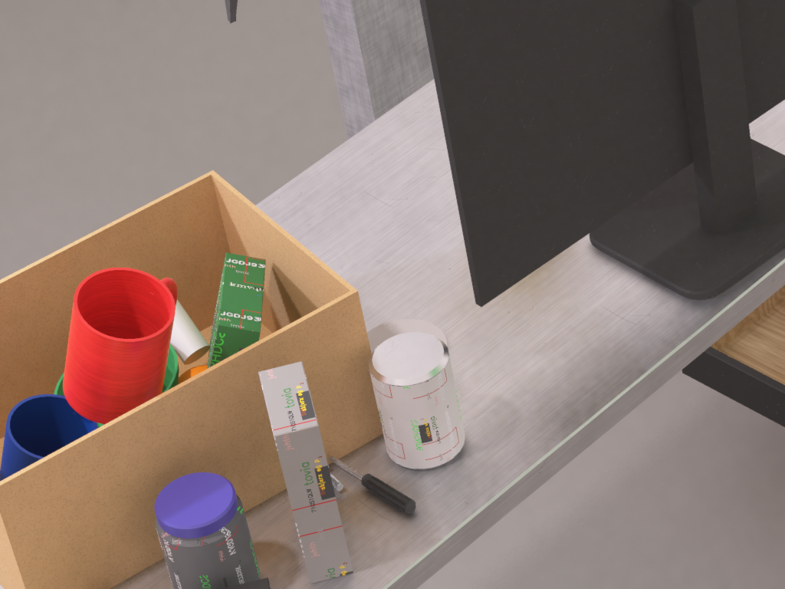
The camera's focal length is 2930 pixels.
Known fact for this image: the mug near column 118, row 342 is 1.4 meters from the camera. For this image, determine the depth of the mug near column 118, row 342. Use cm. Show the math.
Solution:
Depth = 140.0 cm (from the question)
There's nothing to calculate: the depth is 140.0 cm.
